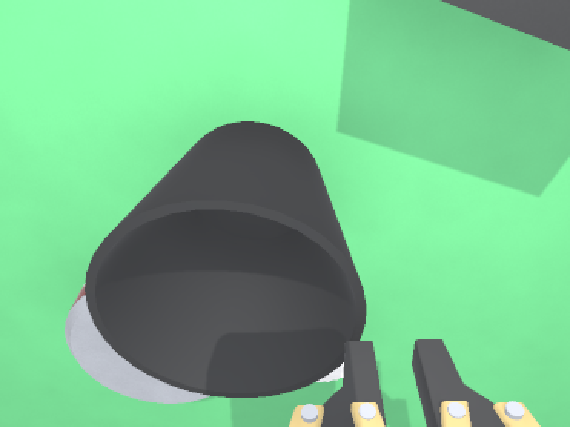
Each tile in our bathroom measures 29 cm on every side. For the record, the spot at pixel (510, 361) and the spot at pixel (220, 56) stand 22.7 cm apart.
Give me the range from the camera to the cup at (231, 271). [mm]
209 millimeters from the camera.

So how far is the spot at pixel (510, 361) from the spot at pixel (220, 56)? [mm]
I get 227 millimeters.

